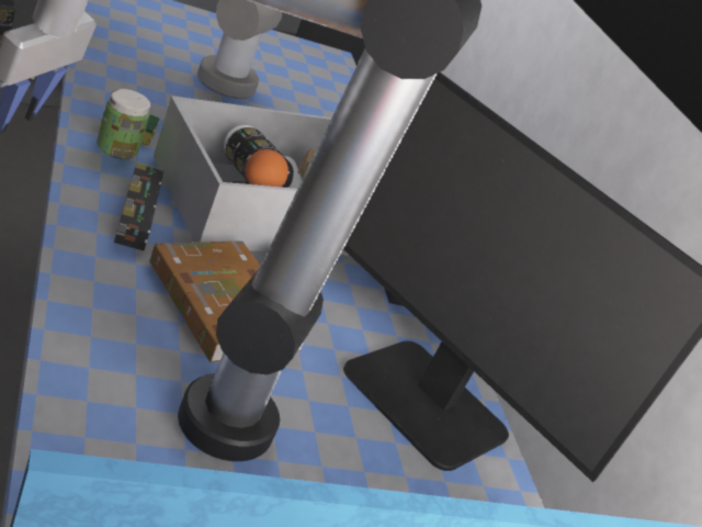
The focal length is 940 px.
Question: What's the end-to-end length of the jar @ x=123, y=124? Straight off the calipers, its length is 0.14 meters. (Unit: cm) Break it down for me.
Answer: Actual size = 14.0 cm, as given
Answer: 14.0 cm
